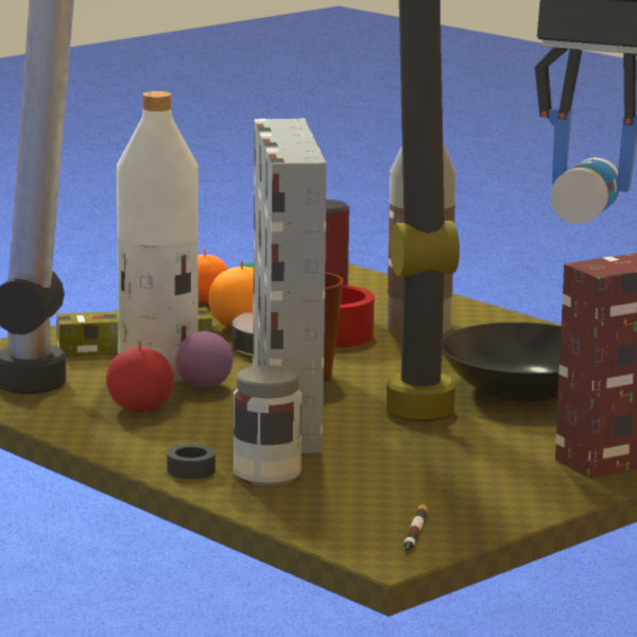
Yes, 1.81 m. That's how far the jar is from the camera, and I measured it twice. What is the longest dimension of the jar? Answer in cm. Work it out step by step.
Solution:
Distance from the camera = 181.0 cm (from the question)
Opposite edges: (267, 365), (267, 485)
Span in pixels = 485 - 365 = 120 px
Focal length ≈ 2420 px
True span = distance from the camera × span in pixels / focal length = 181.0 × 120 / 2420 = 9.0 cm
